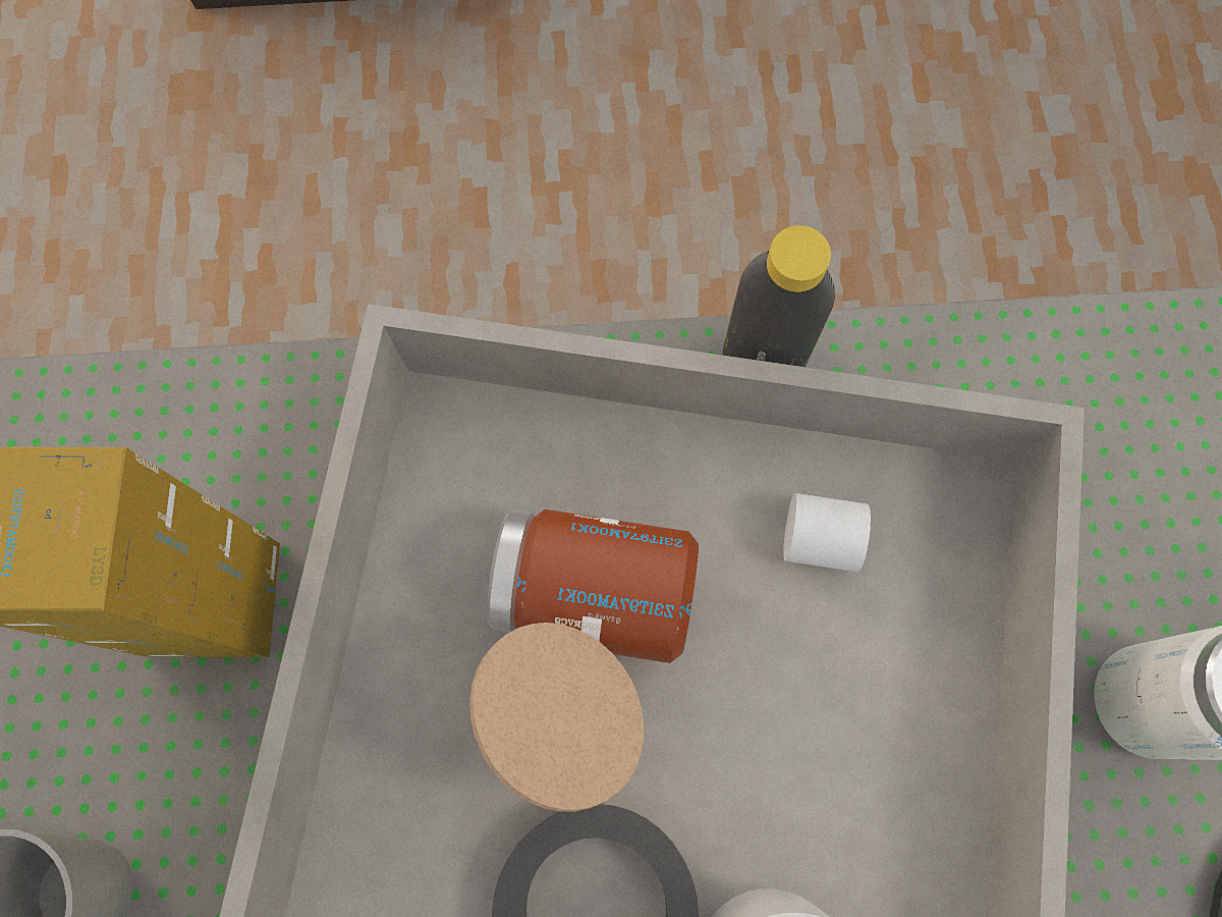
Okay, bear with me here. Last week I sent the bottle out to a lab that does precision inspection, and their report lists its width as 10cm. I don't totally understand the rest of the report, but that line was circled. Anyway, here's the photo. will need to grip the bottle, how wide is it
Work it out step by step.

Actual span = 10.0 cm (as stated)
There's nothing to calculate: the width is 10.0 cm.
